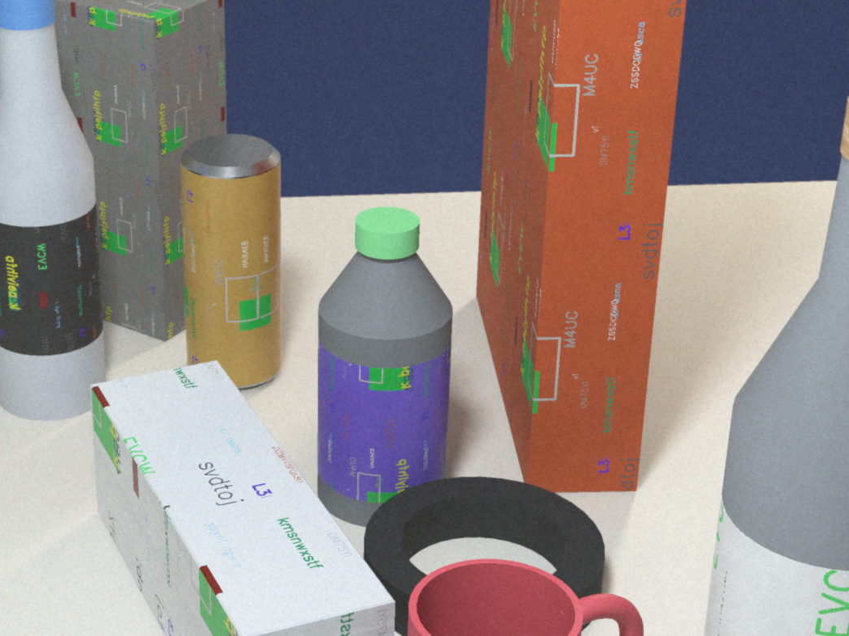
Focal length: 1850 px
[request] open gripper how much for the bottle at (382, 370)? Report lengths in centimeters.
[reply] 6.2
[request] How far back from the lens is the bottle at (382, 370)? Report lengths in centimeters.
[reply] 86
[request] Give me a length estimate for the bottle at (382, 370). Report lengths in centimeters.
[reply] 14.5
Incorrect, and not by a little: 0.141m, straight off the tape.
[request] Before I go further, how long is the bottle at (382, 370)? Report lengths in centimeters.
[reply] 14.1
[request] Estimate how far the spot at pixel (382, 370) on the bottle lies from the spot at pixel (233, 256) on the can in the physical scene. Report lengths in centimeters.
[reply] 14.4
